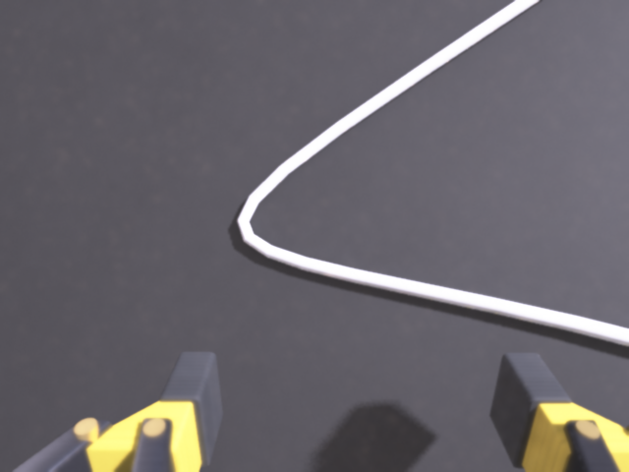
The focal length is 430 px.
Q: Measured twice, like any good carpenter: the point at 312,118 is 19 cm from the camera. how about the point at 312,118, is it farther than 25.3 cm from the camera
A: no
